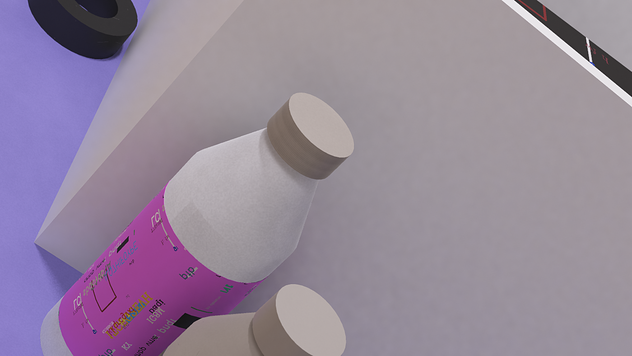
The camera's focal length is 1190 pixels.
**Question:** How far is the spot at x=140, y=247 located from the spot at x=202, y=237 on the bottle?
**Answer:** 0.032 m

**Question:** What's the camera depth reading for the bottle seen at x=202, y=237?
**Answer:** 0.432 m

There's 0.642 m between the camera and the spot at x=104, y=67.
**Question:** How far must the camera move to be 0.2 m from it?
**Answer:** 0.442 m

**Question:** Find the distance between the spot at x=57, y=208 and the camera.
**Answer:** 0.524 m

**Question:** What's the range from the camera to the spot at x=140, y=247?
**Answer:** 0.45 m

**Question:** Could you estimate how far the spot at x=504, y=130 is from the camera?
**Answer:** 0.466 m

